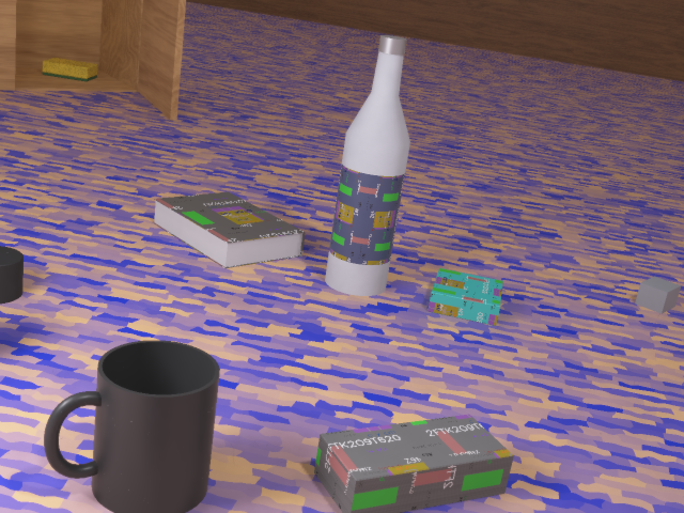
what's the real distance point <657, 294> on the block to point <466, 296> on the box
approx. 28.4 cm
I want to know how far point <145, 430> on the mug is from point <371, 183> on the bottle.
approx. 49.6 cm
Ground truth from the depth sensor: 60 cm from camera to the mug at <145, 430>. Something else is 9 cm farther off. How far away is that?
69 cm
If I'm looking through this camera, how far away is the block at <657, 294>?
approx. 115.1 cm
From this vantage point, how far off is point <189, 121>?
approx. 181.4 cm
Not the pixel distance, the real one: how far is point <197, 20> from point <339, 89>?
approx. 125.8 cm
